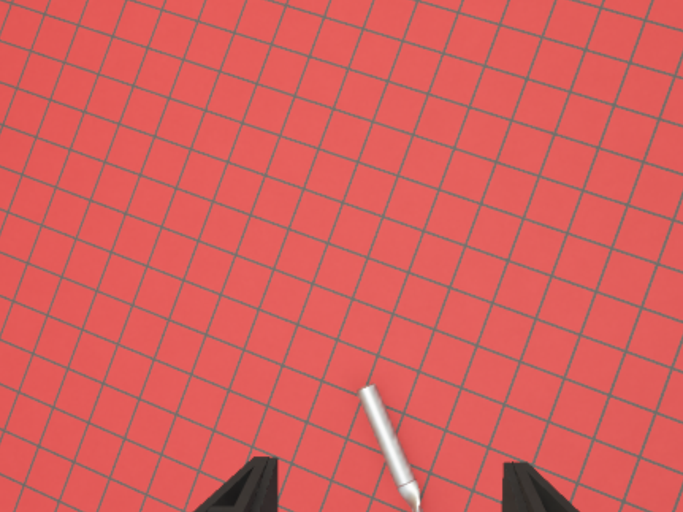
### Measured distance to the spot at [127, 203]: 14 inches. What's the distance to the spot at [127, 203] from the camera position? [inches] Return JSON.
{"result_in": 14}

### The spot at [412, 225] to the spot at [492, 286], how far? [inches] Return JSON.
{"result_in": 1.5}

